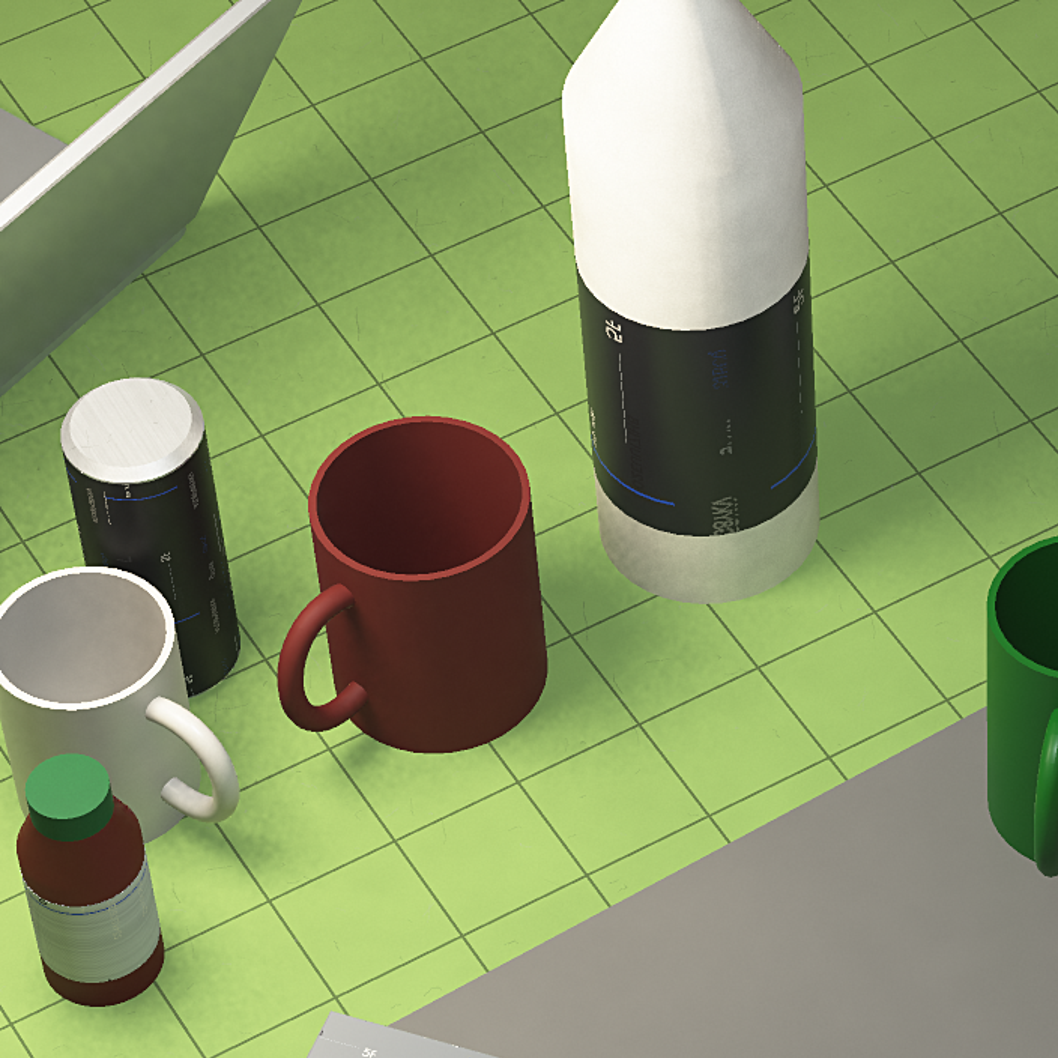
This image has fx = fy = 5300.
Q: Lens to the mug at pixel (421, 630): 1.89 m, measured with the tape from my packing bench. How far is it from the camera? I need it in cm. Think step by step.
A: Depth = 189.0 cm, as given
Answer: 189.0 cm
